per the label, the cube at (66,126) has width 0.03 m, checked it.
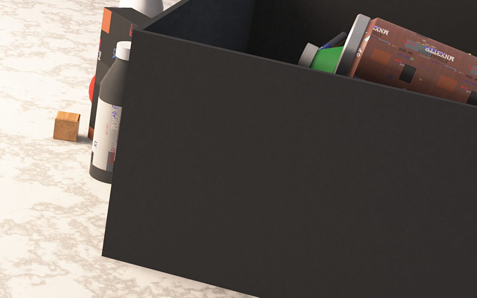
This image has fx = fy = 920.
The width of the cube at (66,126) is 0.03 m.
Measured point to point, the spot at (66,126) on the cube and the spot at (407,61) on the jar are 0.44 m apart.
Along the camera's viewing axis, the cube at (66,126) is 1.13 m out.
